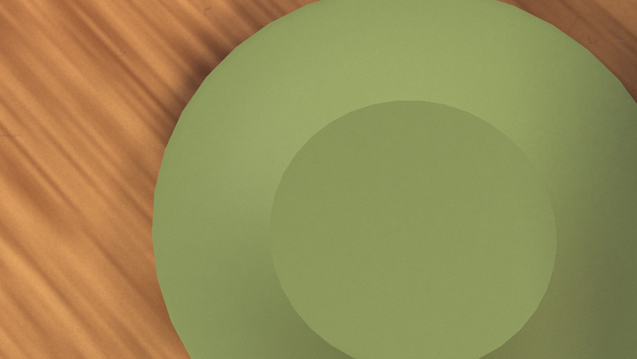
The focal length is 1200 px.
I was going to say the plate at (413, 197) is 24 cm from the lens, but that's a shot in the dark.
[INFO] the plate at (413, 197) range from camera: 38.4 cm
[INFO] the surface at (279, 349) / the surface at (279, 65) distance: 9.3 cm
